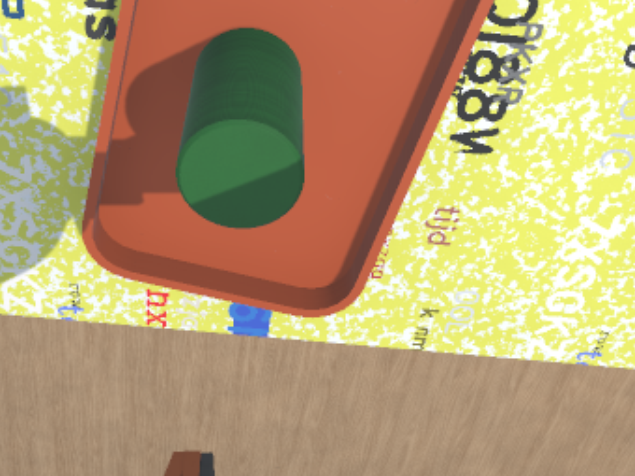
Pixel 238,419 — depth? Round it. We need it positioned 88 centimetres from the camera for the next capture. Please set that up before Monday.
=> 136 centimetres.
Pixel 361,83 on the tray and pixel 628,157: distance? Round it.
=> I'd say 10 centimetres.
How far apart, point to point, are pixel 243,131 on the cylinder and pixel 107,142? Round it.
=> Approximately 7 centimetres.
